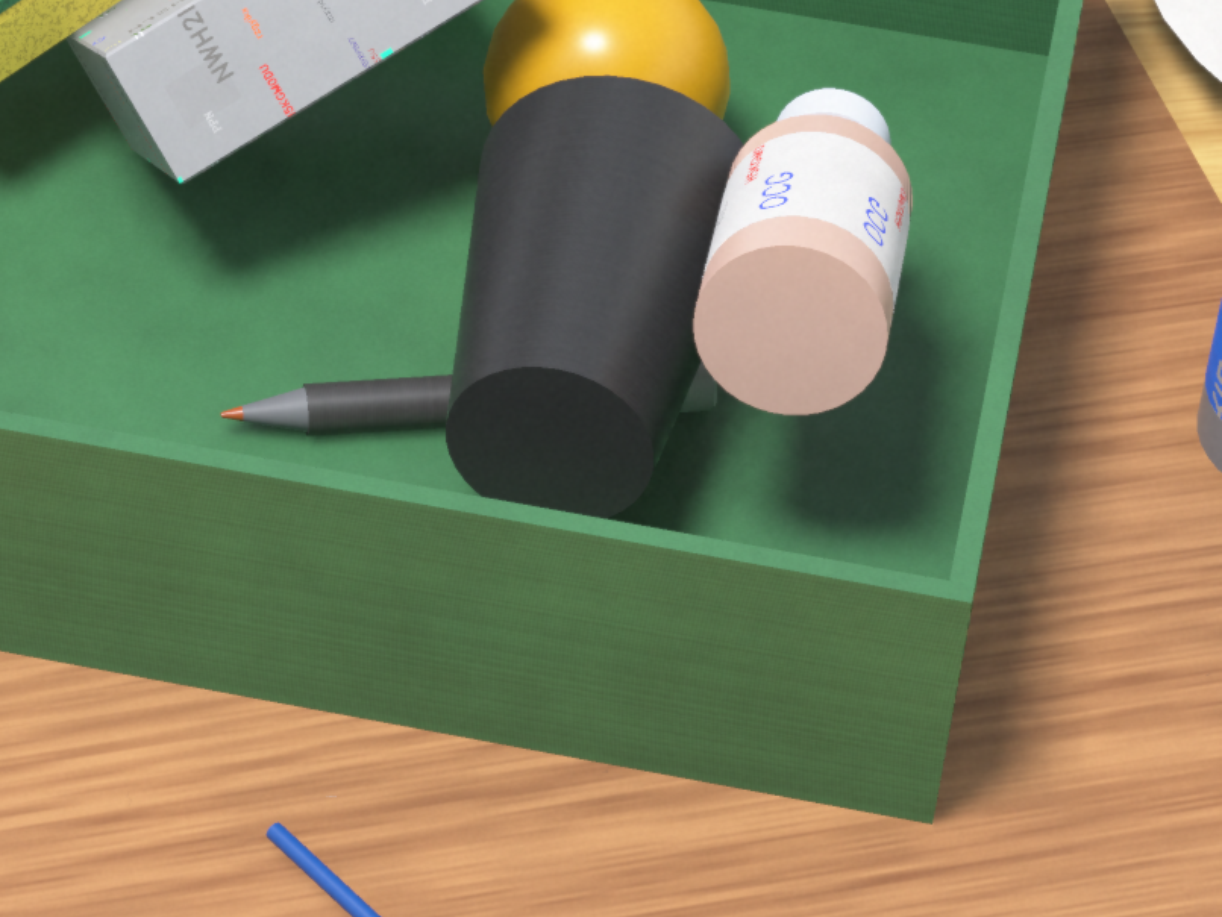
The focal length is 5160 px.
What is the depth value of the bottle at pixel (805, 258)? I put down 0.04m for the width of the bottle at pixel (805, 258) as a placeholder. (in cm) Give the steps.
True size ≈ 4.6 cm
Edge pixels: (714, 229), (900, 273)
Apparent size = sqrt((900 - 714)^2 + (273 - 229)^2) = 191 px
Distance from the camera = focal length * true size / apparent size = 5160 * 4.6 / 191 = 124.3 cm
